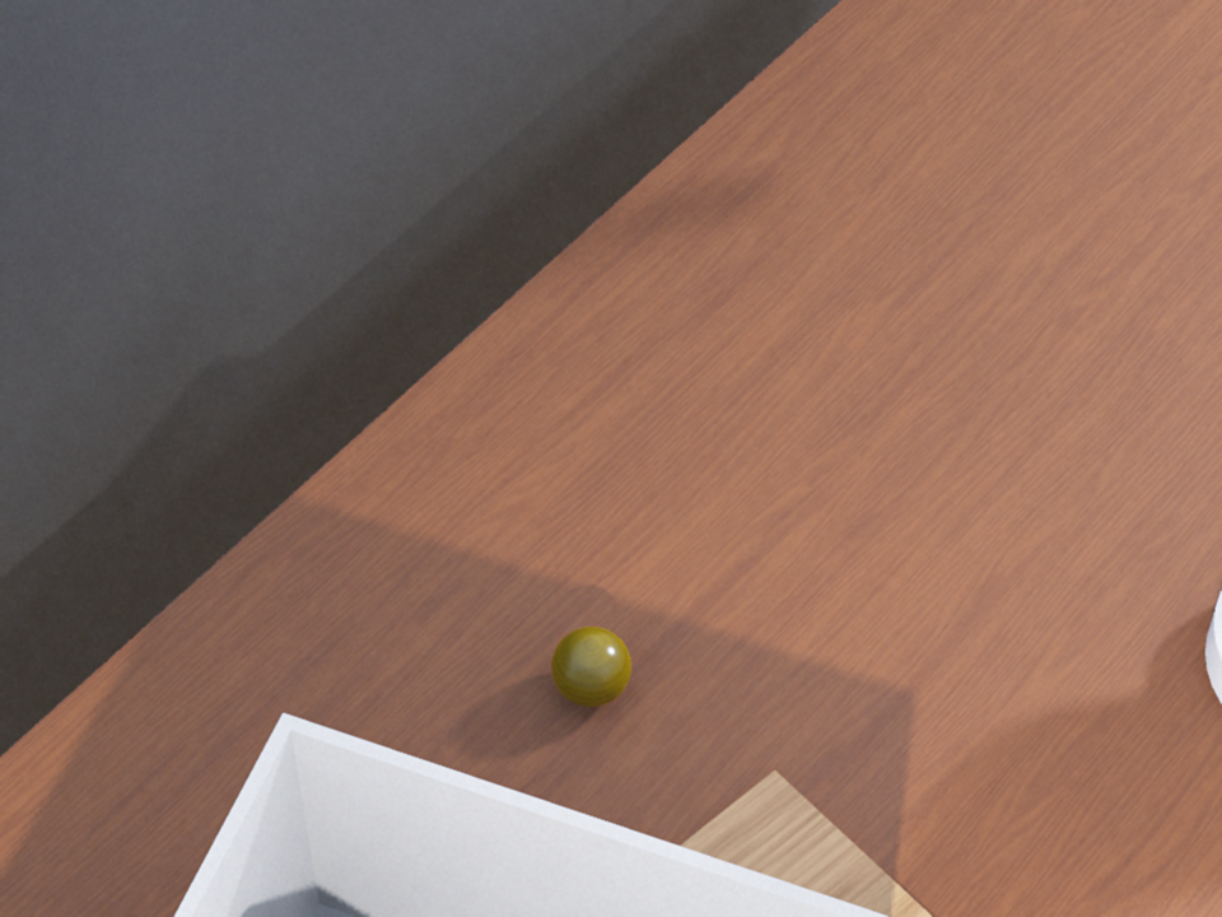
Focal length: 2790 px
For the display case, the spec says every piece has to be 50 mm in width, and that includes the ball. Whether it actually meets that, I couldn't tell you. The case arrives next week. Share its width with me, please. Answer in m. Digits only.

0.04

